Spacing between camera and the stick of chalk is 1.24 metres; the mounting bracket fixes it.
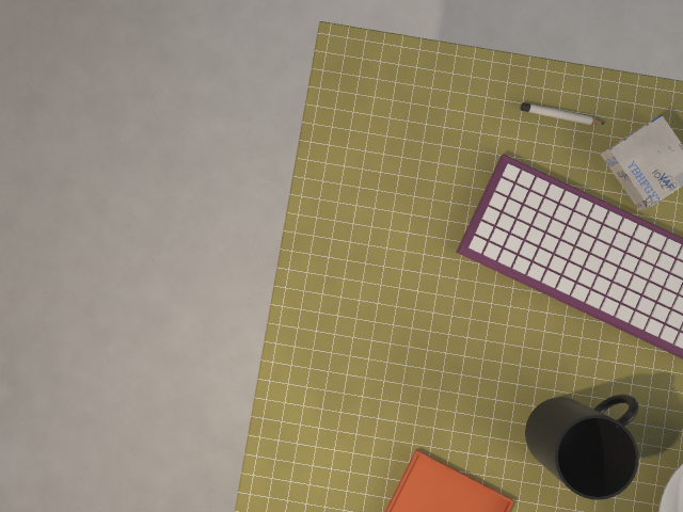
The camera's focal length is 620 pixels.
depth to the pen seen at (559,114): 0.75 metres
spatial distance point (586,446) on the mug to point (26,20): 1.44 metres
